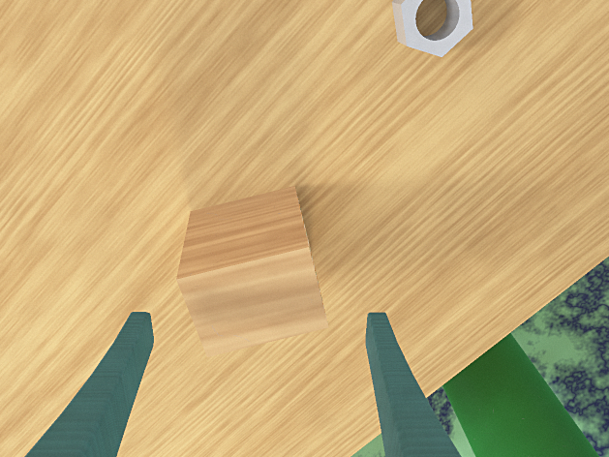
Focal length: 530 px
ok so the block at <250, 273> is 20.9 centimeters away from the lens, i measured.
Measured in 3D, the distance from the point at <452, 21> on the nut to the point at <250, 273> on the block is 13.6 centimeters.
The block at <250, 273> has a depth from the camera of 20.9 centimeters.
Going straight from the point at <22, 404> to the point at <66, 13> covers 21.8 centimeters.
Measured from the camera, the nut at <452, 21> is 22.7 centimeters away.
